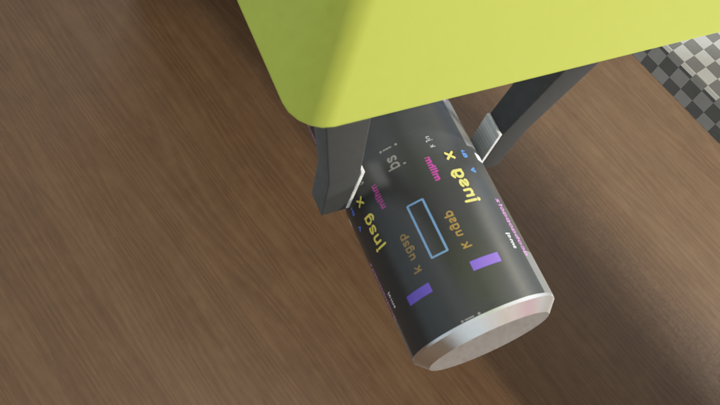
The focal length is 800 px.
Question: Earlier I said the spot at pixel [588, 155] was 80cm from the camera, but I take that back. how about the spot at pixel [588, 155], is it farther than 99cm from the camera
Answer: yes

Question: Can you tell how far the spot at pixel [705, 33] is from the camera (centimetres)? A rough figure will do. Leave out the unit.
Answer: 22

